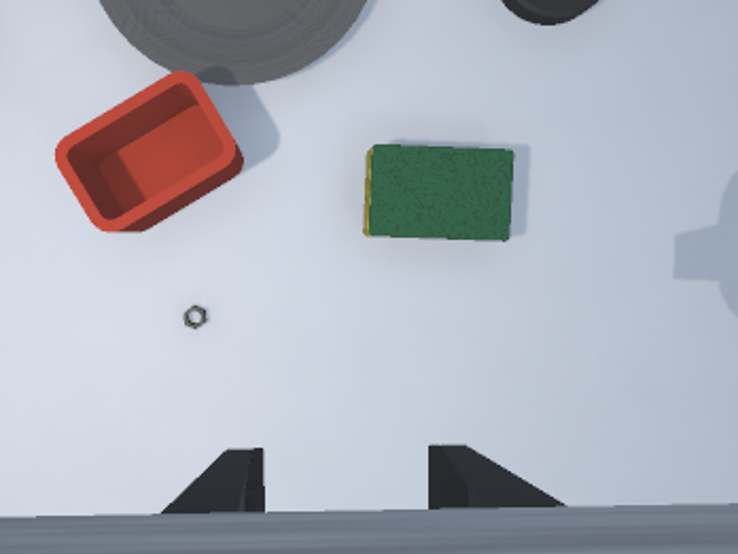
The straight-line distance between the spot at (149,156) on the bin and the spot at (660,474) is 47.9 cm.
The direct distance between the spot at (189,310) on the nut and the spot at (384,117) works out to 21.4 cm.
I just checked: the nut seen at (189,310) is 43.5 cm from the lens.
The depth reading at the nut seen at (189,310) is 43.5 cm.
